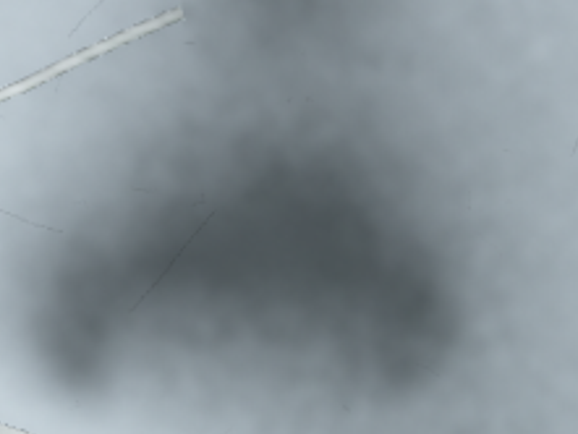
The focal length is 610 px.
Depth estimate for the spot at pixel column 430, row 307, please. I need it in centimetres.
17.9 cm.
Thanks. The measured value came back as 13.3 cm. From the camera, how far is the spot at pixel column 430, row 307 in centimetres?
13.3 cm.
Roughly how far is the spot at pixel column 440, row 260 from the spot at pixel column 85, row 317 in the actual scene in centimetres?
7.8 cm.
